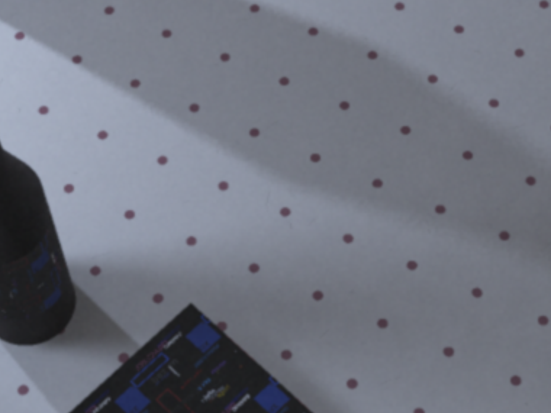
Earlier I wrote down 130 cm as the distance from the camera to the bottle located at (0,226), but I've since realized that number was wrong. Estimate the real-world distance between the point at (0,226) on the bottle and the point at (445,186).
32.1 cm.
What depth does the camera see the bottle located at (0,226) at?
93.5 cm.
